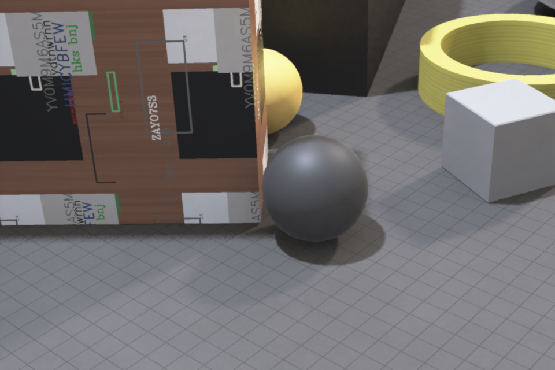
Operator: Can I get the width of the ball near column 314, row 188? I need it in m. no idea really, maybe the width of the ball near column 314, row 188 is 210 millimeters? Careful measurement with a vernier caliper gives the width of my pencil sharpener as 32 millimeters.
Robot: 0.038 m
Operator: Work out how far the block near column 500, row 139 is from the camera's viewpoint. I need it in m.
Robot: 0.346 m
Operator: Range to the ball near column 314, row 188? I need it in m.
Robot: 0.315 m
